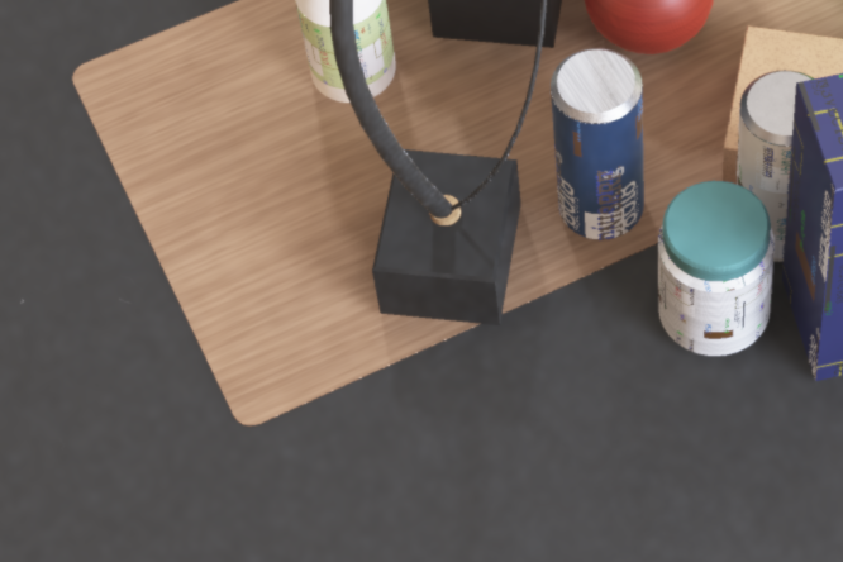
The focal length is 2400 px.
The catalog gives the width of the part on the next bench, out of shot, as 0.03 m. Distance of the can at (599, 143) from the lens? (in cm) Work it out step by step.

Real size ~ 5.1 cm
Edges: (554, 145), (641, 143)
Size in the image = sqrt((641 - 554)**2 + (145 - 143)**2) = 87 px
Depth = focal length * real size / size in the image = 2400 * 5.1 / 87 = 140.7 cm
